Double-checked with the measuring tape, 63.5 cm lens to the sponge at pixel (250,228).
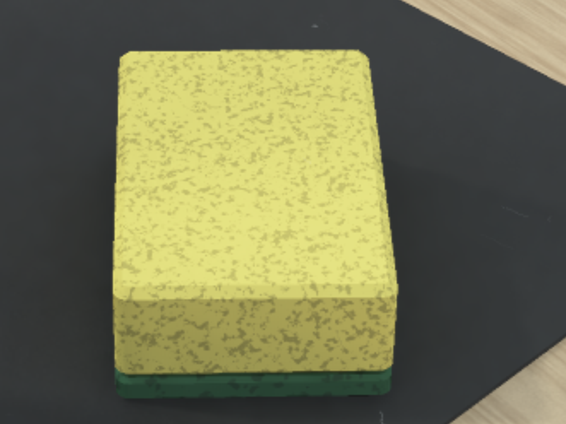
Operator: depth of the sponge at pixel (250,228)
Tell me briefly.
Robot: It's 63.5 cm away.
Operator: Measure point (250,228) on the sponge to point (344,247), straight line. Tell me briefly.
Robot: Straight line: 2.8 cm.
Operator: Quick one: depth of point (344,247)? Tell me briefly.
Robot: The camera is 62.9 cm from point (344,247).
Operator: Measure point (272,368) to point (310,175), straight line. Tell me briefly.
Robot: Straight line: 6.1 cm.
